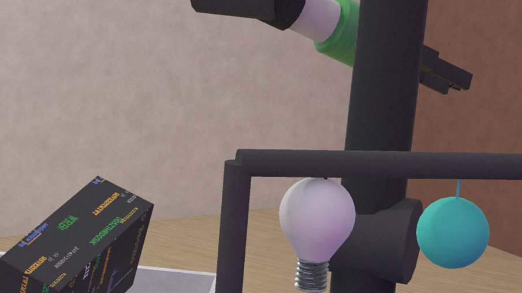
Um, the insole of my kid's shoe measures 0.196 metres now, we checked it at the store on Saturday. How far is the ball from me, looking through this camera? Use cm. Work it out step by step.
True size ≈ 5.6 cm
Edge pixels: (416, 233), (489, 233)
Size in the image = 489 - 416 = 73 px
Focal length ≈ 1450 px
Depth = focal length × true size / size in the image = 1450 × 5.6 / 73 = 111.2 cm
